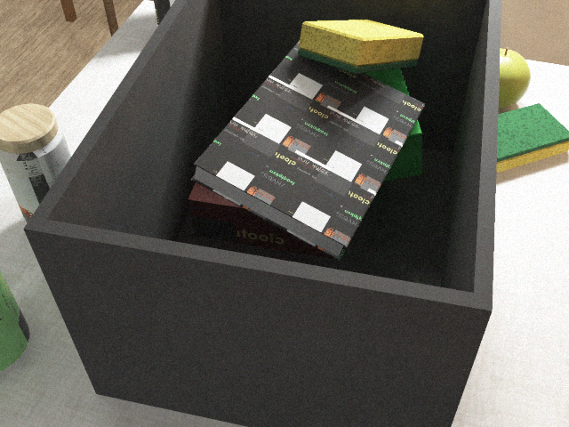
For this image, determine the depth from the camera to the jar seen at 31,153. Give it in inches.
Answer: 25.3 inches
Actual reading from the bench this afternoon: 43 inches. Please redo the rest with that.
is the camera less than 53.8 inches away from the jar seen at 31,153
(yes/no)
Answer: yes
